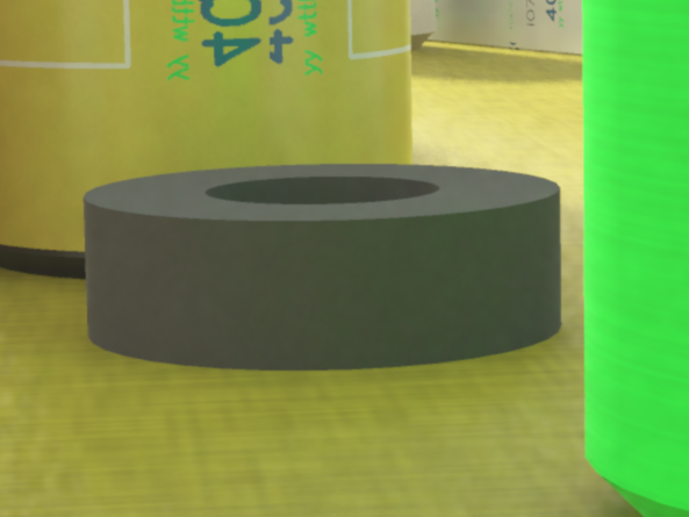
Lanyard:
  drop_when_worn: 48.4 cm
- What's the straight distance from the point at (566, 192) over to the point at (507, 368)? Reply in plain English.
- The distance is about 18.4 cm.
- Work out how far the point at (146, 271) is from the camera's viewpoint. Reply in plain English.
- About 35.3 cm from the camera.
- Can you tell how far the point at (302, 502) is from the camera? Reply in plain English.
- Close to 27.5 cm.
